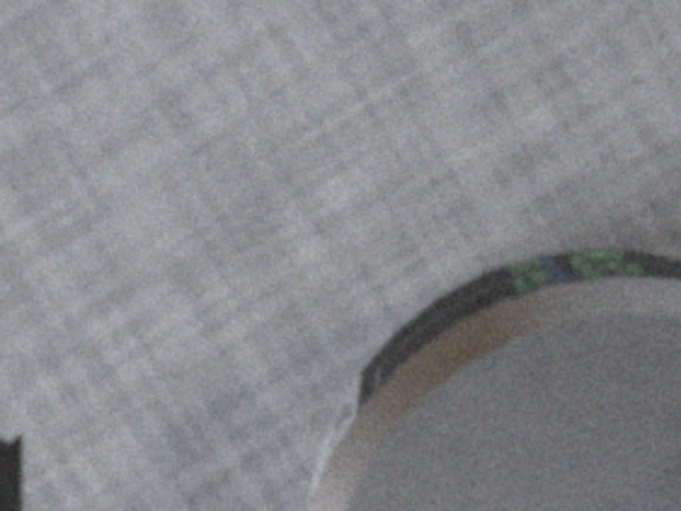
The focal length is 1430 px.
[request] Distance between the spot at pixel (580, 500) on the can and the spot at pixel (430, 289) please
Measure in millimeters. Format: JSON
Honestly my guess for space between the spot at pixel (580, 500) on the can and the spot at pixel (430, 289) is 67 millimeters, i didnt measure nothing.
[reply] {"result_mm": 44}
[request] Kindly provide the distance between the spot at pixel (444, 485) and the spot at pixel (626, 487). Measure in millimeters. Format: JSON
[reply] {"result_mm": 22}
